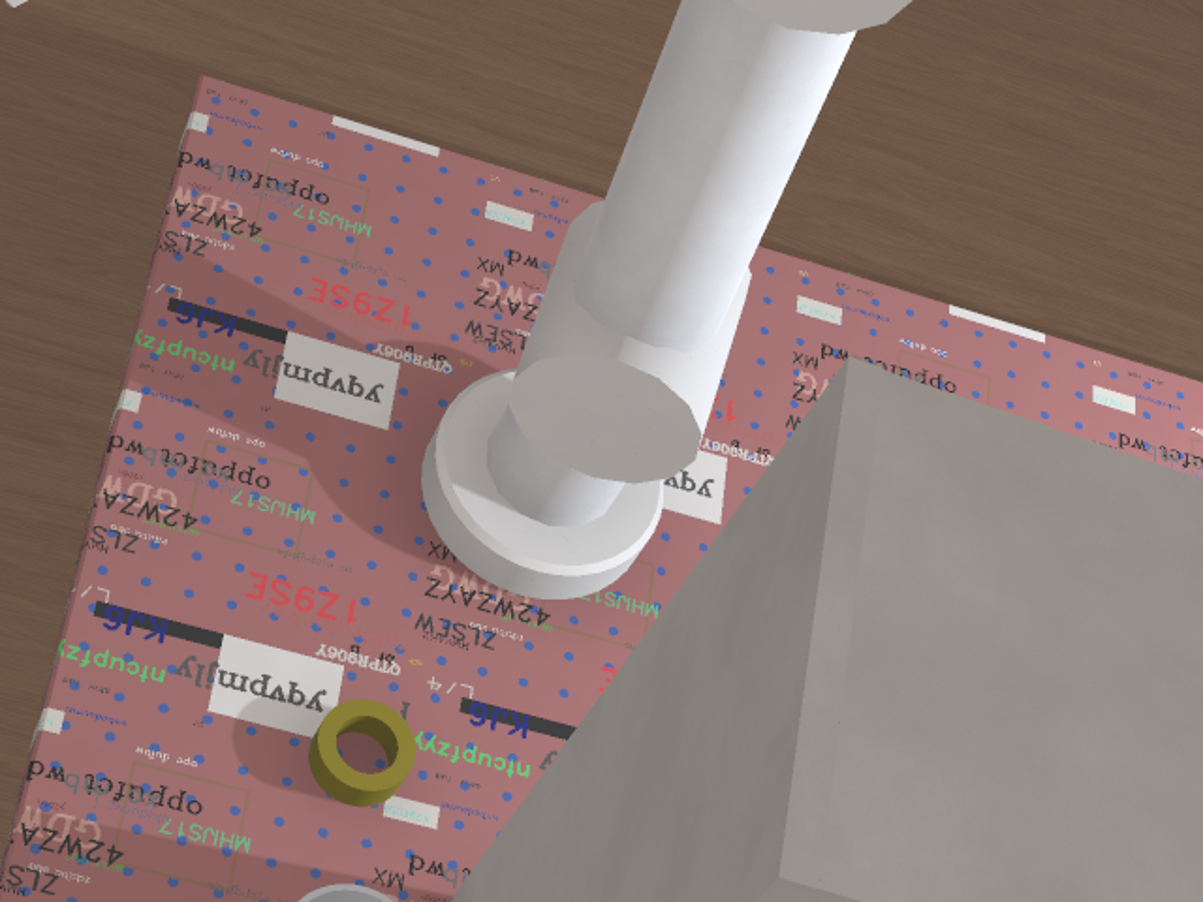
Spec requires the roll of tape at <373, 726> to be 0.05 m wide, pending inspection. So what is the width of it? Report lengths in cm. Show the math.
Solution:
Depth ≈ 150.4 cm
Endpoints: (319, 731), (406, 774)
Apparent size = √((406 − 319)² + (774 − 731)²) = 97 px
Focal length ≈ 3020 px
Real size = depth × apparent size / focal length = 150.4 × 97 / 3020 = 4.8 cm
